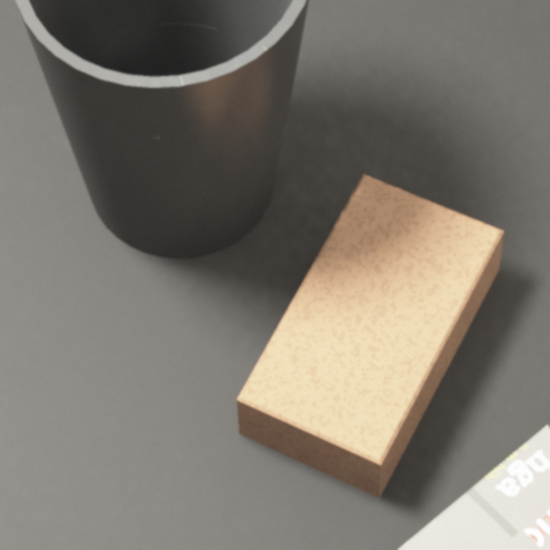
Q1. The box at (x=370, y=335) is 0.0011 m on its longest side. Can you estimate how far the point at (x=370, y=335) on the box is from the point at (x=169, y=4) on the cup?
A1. 0.105 m

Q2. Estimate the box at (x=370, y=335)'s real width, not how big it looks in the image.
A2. 0.042 m

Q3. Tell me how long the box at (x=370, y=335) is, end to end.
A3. 0.0011 m can't be right. It looks like about 0.077 m.

